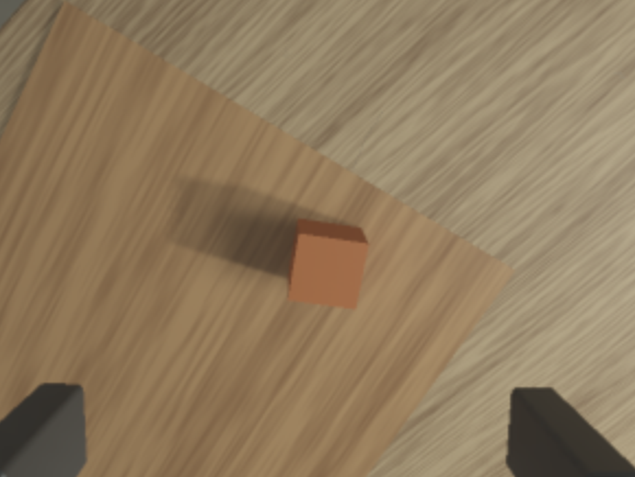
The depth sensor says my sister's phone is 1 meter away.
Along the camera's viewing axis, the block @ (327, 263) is 0.333 meters out.
